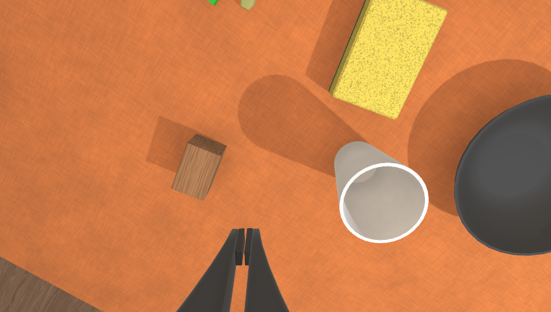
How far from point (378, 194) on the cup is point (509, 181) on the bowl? About 167 mm.
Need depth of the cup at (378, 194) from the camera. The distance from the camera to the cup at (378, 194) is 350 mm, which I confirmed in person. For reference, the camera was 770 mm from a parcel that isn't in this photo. Using the given value, 350 mm.
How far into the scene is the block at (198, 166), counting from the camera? It's 345 mm away.
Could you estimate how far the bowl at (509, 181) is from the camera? The depth is 380 mm.
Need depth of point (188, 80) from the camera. It's 359 mm away.
